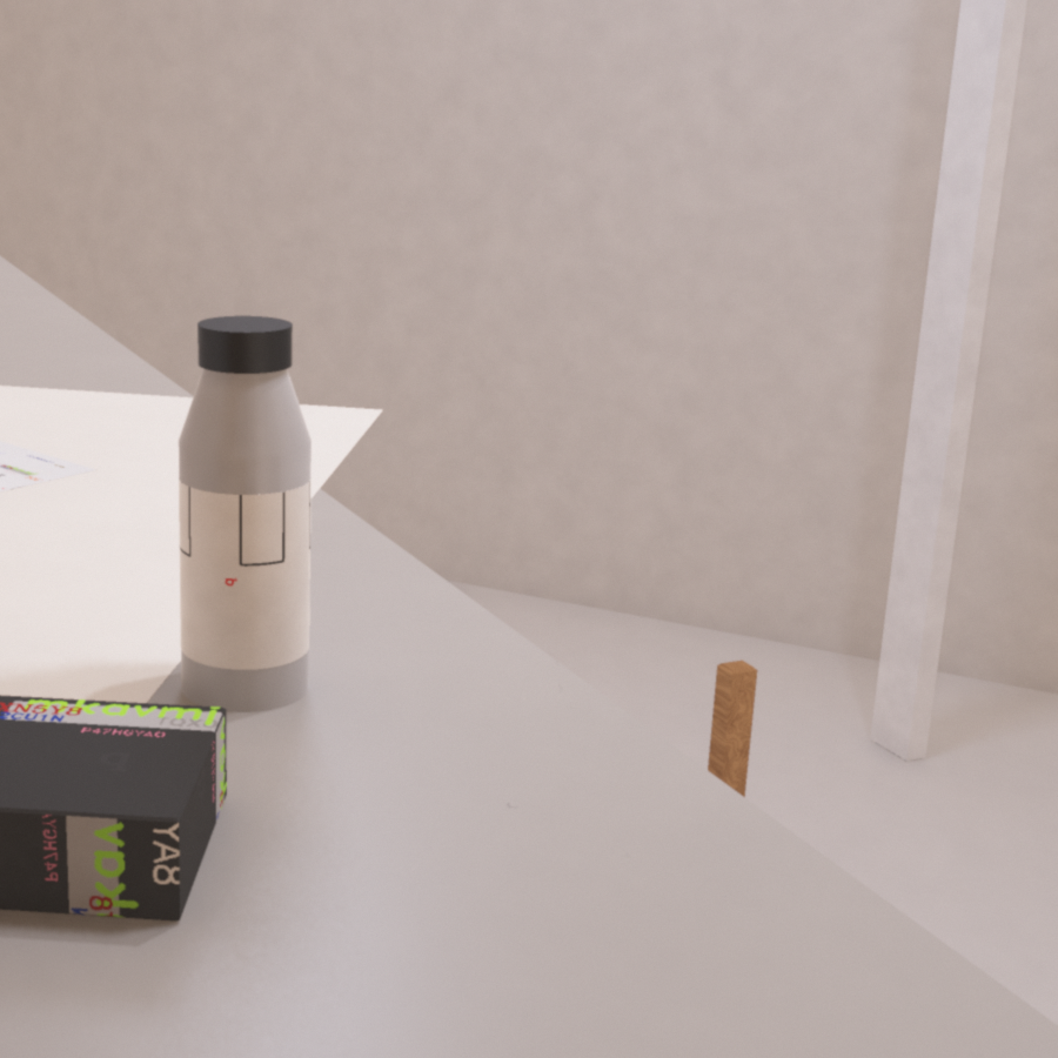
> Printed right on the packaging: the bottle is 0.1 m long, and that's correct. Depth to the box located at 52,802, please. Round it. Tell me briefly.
0.32 m from the camera.
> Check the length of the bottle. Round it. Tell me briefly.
The answer is 0.1 m.
